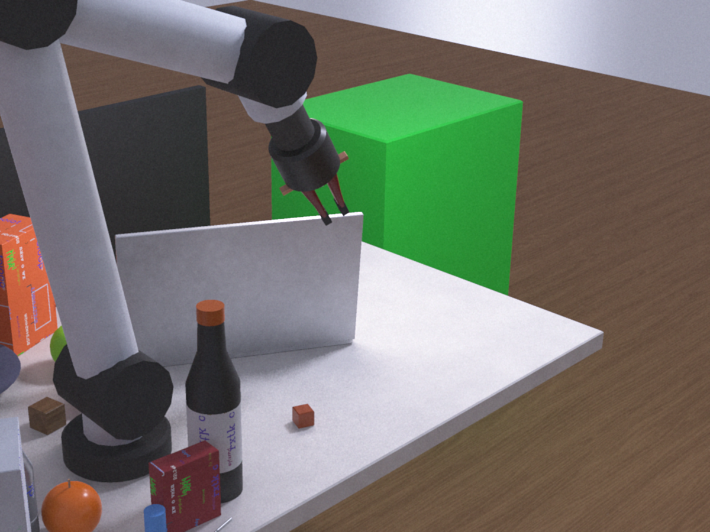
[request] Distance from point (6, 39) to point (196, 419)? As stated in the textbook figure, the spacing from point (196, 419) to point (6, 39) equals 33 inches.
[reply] 33 inches
